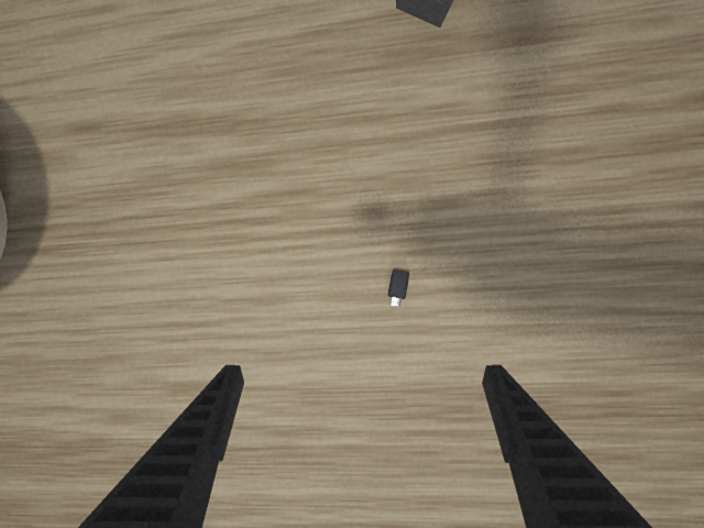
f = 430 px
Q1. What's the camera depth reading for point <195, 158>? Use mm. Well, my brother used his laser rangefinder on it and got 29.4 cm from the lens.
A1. 294 mm

